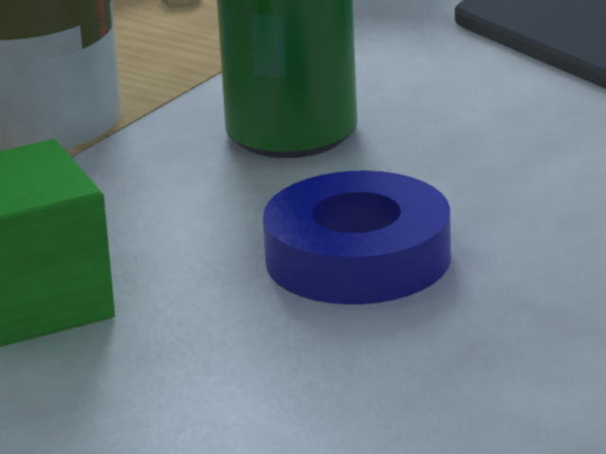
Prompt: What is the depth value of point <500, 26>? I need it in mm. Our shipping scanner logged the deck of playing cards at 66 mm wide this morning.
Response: Roughly 1018 mm

